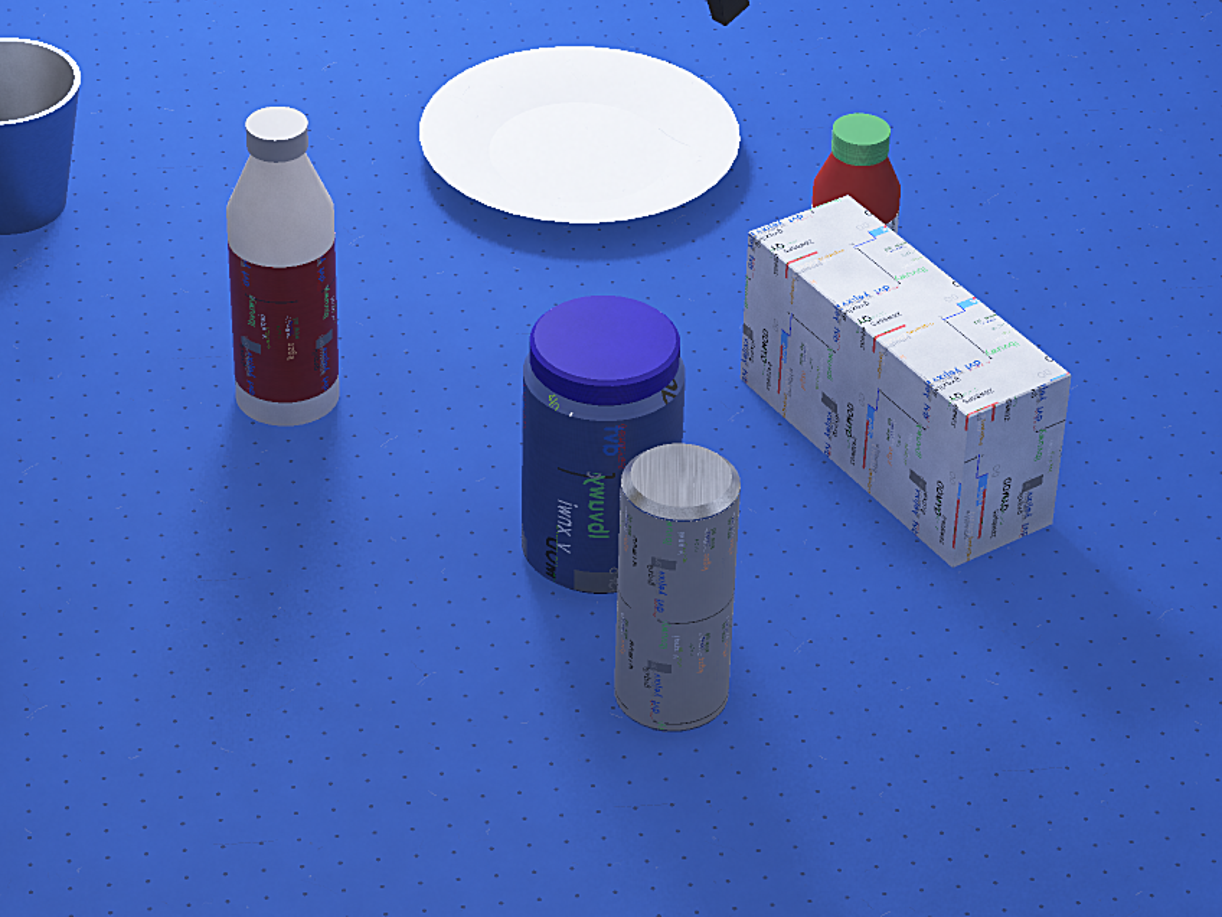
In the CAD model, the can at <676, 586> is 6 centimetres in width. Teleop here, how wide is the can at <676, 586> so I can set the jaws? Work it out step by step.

Real size ~ 6.0 cm (as stated)
No estimate is needed, so the answer is 6.0 cm.
